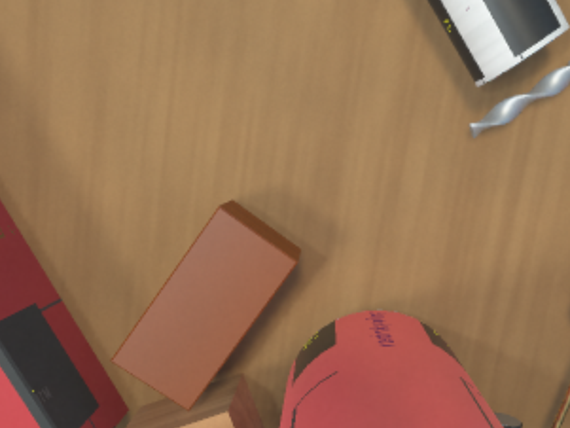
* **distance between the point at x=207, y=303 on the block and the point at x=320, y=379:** 4.9 cm
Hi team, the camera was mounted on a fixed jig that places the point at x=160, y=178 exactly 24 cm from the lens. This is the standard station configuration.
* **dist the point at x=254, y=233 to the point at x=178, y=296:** 3.1 cm
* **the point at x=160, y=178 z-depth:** 24 cm
